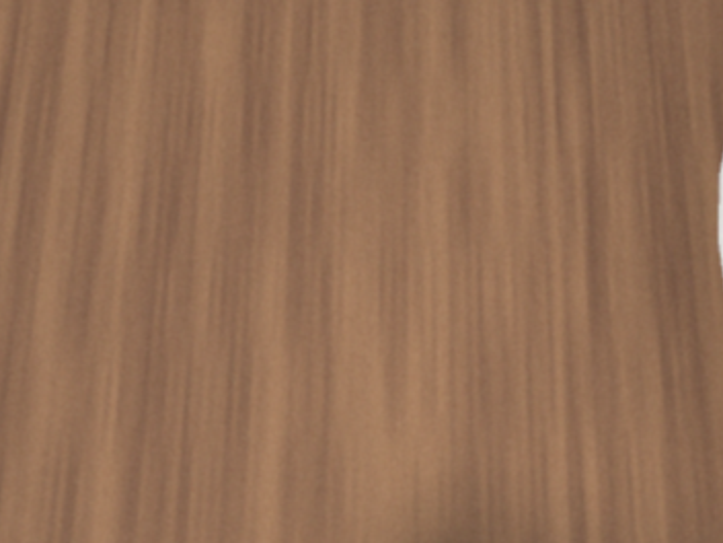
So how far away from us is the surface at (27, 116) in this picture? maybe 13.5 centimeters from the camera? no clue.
20.4 centimeters
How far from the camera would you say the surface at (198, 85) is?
20 centimeters
